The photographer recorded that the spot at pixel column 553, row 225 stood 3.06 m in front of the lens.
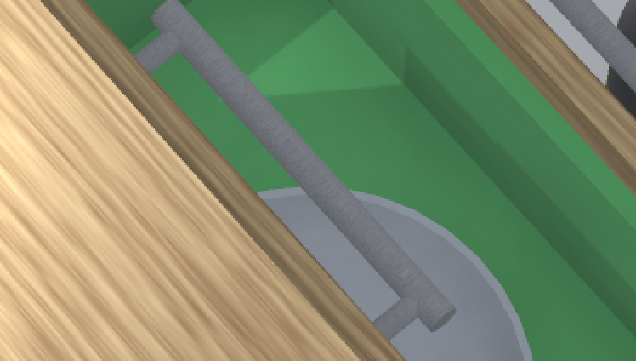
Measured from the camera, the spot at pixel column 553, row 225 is 3.06 m away.
